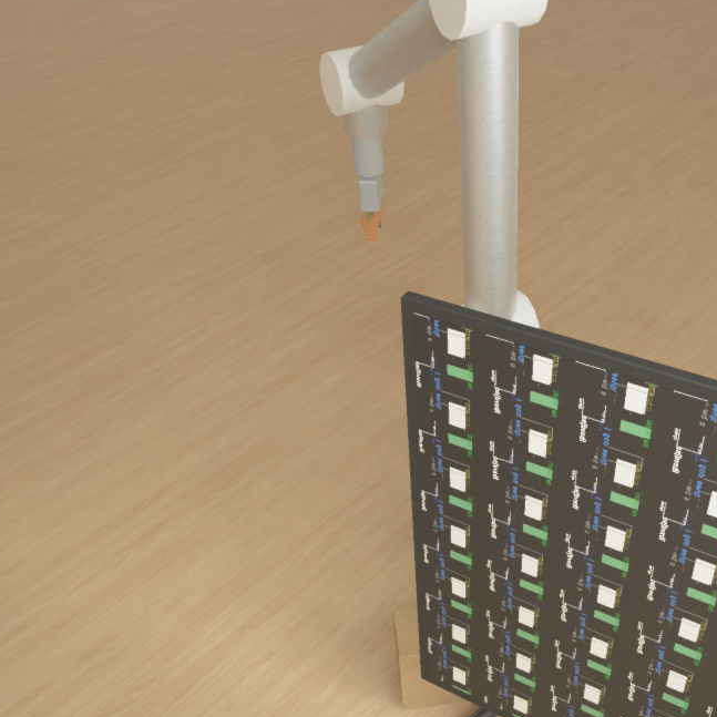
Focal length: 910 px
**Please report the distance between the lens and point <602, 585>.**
about 565mm

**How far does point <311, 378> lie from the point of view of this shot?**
about 1309mm

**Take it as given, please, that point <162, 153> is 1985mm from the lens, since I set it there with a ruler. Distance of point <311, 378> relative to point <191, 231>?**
about 520mm

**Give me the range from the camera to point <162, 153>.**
1985mm

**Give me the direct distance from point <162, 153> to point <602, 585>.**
about 1632mm

